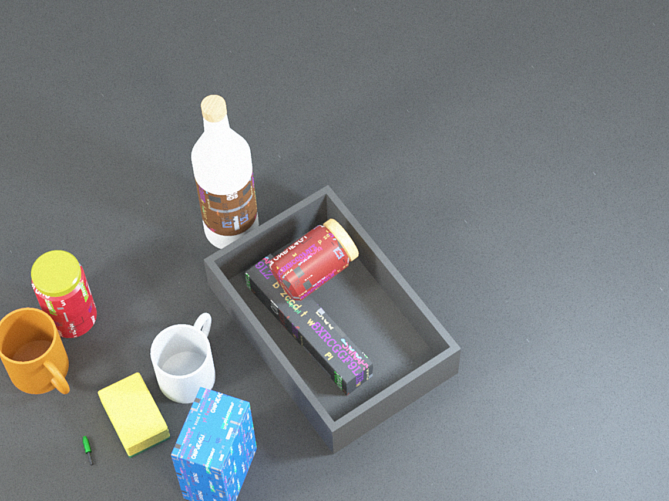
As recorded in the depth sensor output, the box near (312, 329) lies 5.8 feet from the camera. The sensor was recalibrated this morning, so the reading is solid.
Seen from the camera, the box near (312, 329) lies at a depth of 5.8 feet.
